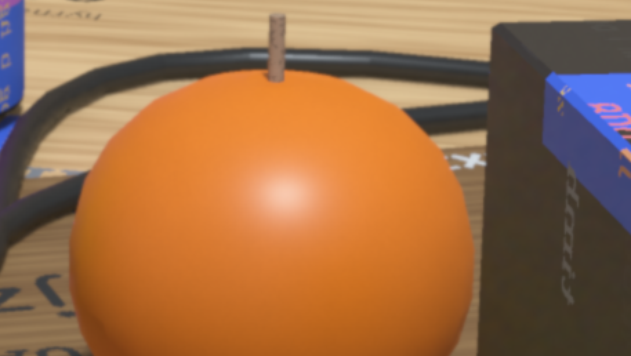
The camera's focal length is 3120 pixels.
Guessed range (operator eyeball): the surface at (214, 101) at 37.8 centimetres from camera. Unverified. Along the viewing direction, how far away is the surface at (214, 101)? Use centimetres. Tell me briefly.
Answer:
The distance between the lens and the surface at (214, 101) is 46.4 centimetres.
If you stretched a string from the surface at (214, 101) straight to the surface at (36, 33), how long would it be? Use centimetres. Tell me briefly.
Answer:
Taking depth into account, the surface at (214, 101) and the surface at (36, 33) are 27.5 centimetres apart.
